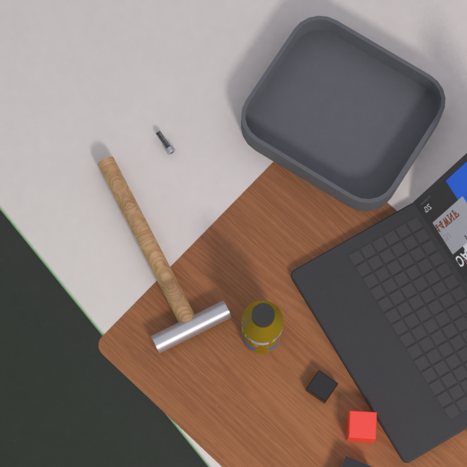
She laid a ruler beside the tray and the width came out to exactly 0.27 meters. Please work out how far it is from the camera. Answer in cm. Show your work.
True span: about 27.0 cm (your figure)
Endpoints: (268, 67), (417, 157)
Apparent span = sqrt((417 - 268)^2 + (157 - 67)^2) = 174 px
Focal length: about 1590 px
Depth = focal length * true span / apparent span = 1590 * 27.0 / 174 = 246.7 cm
